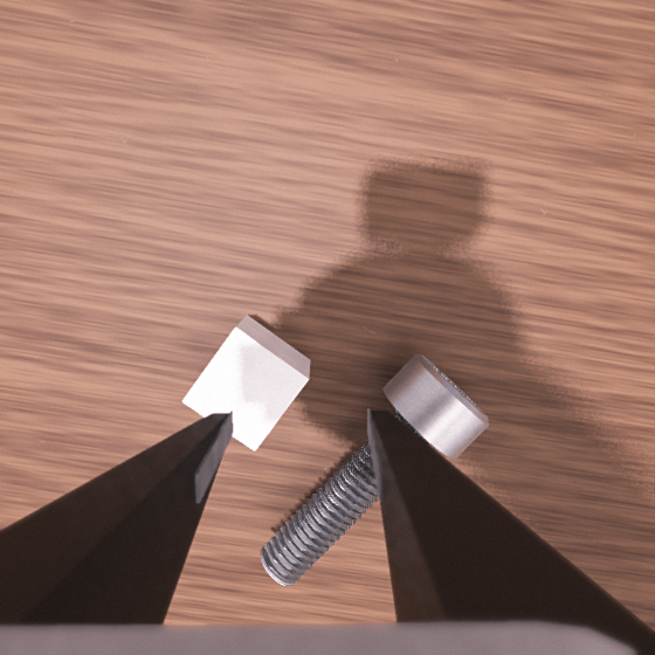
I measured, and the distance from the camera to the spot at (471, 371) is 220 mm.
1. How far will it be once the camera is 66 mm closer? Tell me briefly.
That would be 154 mm.
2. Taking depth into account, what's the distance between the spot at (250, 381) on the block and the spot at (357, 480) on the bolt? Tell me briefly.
It comes to 55 mm.
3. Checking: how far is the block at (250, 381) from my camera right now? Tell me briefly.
The camera is 190 mm from the block at (250, 381).
